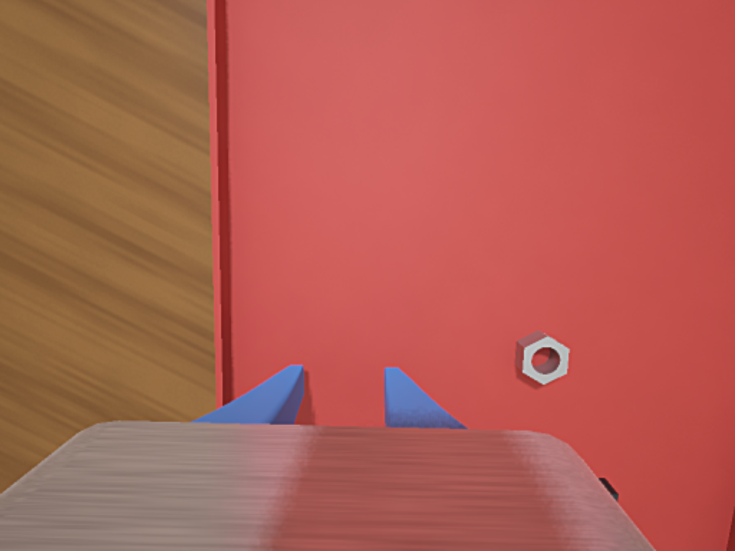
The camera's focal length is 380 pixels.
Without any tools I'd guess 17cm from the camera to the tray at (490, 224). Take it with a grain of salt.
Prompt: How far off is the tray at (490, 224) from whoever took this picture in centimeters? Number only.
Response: 14.1

